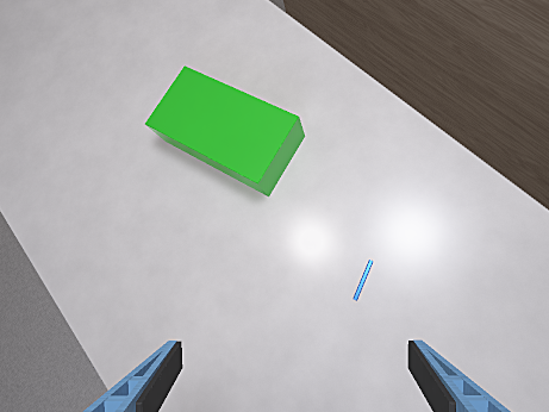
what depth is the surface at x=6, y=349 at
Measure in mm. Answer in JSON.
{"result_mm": 1332}
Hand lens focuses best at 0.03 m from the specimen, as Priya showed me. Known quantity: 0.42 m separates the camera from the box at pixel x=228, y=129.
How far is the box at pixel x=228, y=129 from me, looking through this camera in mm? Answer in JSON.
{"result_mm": 420}
